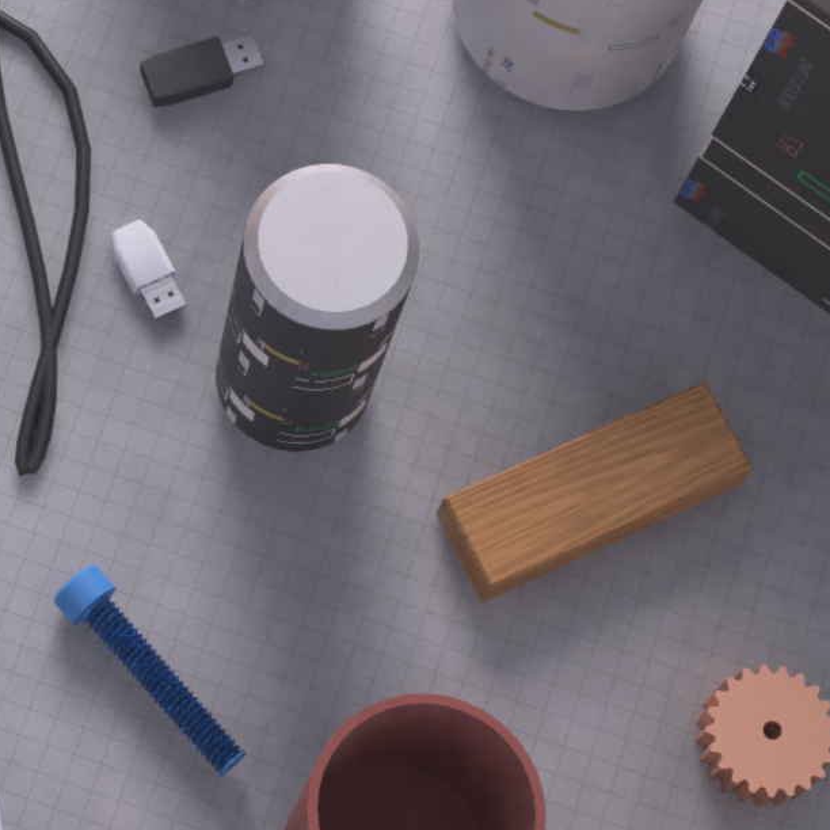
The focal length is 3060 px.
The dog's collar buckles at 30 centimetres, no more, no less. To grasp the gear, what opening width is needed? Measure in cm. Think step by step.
Distance from the camera: about 99.1 cm
Edge pixels: (720, 783), (817, 686)
Size in the image = sqrt((817 - 720)^2 + (783 - 686)^2) = 137 px
Actual size = distance from the camera * size in the image / focal length = 99.1 * 137 / 3060 = 4.4 cm
